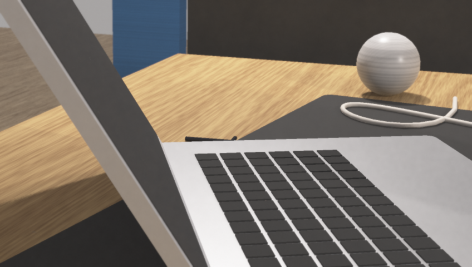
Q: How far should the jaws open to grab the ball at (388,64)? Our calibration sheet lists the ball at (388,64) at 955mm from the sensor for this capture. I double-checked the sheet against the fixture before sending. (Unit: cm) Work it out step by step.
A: Distance ≈ 95.5 cm (given)
Opposite edges: (357, 63), (419, 63)
Span in pixels = 419 − 357 = 62 px
Focal length ≈ 920 px
Physical span = distance × span in pixels ÷ focal length = 95.5 × 62 ÷ 920 = 6.4 cm
